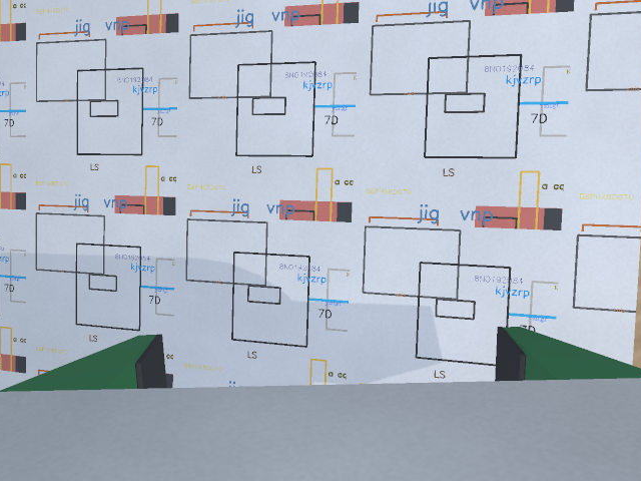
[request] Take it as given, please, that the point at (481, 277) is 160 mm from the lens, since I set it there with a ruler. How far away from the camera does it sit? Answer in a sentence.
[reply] The camera sees the point at (481, 277) at a depth of 160 mm.
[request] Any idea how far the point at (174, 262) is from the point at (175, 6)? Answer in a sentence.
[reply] In the real scene, the point at (174, 262) and the point at (175, 6) are separated by 82 mm, point to point.
